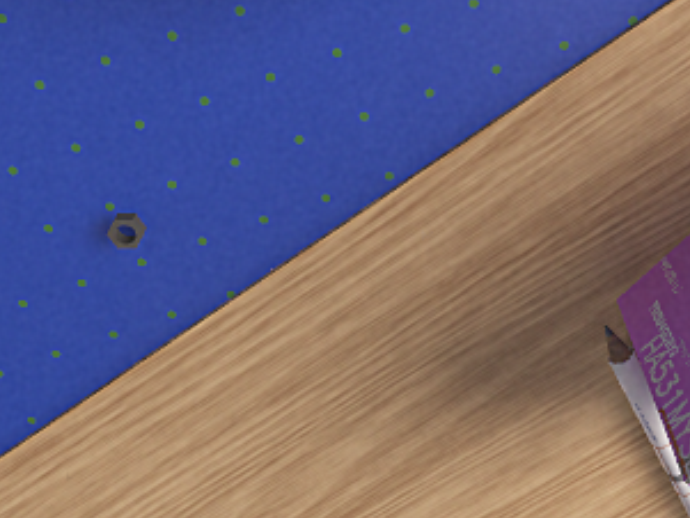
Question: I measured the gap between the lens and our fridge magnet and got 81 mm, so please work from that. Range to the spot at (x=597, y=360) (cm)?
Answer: Its depth is about 35.3 centimetres.

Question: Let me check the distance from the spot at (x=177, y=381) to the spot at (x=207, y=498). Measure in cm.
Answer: I get 5.1 centimetres.

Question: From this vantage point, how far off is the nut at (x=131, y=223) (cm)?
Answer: The depth is 33.1 centimetres.

